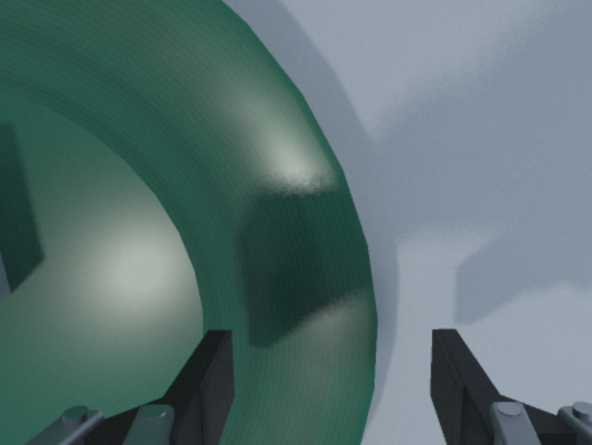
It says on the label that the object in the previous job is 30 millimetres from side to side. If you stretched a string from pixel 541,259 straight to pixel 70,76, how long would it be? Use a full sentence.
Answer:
As the crow flies, pixel 541,259 to pixel 70,76 is 156 millimetres.
